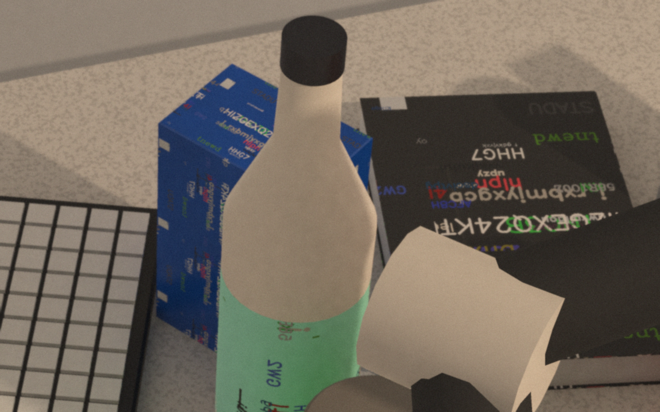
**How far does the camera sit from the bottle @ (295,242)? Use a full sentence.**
The z-distance from the camera to the bottle @ (295,242) is 97.5 cm.

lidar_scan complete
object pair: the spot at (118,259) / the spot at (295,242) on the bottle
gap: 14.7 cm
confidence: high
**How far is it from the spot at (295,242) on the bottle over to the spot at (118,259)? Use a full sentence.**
Taking depth into account, the spot at (295,242) on the bottle and the spot at (118,259) are 14.7 cm apart.

